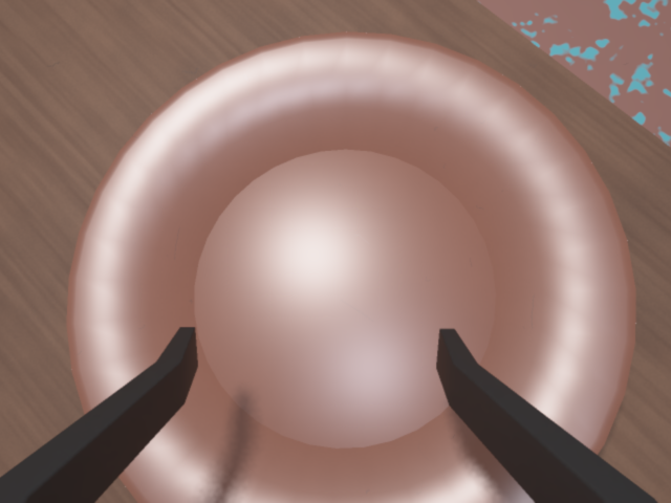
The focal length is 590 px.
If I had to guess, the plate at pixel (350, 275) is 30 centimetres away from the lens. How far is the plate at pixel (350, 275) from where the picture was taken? Close to 21 centimetres.
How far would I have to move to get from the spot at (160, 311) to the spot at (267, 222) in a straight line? Around 5 centimetres.
